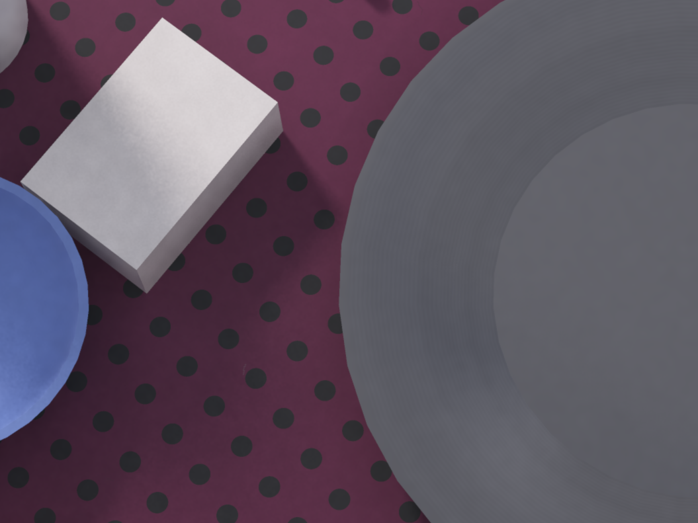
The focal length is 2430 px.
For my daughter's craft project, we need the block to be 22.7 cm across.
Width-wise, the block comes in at 7.1 cm.
